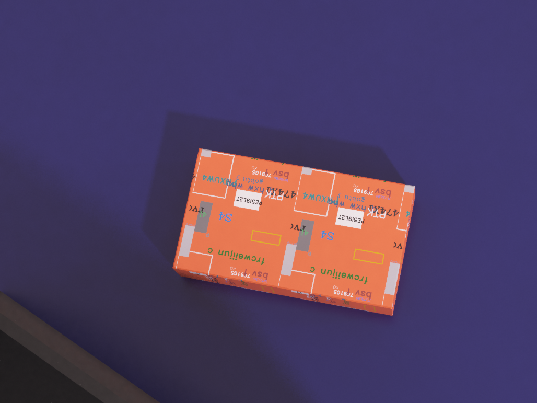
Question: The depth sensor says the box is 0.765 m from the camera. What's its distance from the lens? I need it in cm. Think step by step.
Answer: Distance from the camera ≈ 76.5 cm, as given
Answer: 76.5 cm
